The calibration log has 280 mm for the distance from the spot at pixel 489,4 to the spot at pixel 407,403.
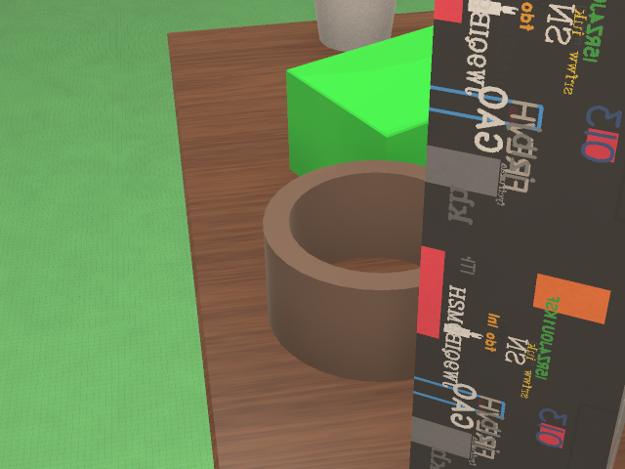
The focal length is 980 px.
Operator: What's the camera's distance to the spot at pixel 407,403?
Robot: about 511 mm
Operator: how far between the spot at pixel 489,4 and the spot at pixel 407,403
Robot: 280 mm
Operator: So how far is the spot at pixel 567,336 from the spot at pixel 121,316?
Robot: about 1591 mm
